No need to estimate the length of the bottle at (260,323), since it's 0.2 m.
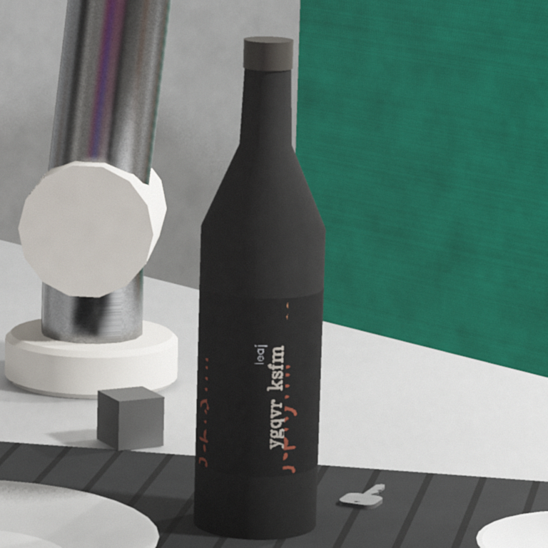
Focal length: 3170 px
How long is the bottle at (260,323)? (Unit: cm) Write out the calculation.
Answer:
Physical span ≈ 20.0 cm, as given
Answer: 20.0 cm
